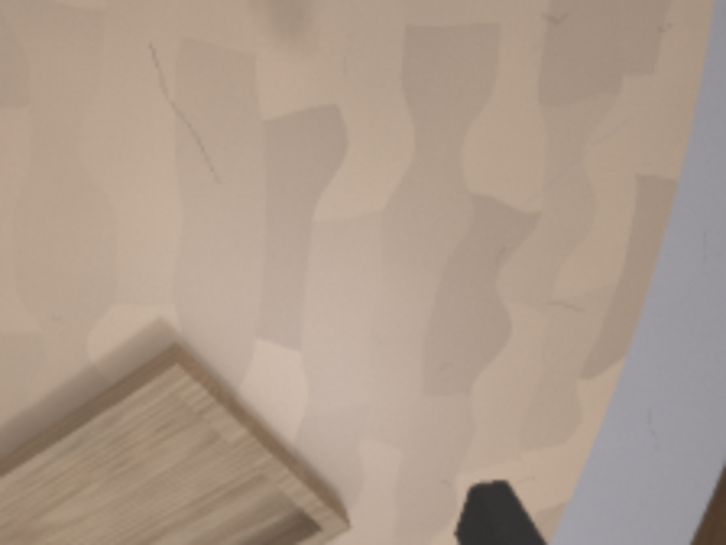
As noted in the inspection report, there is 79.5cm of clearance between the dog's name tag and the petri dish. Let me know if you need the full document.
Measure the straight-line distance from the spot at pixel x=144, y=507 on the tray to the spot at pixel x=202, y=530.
I'd say 2.5cm.
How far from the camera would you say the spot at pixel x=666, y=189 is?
Roughly 25cm.
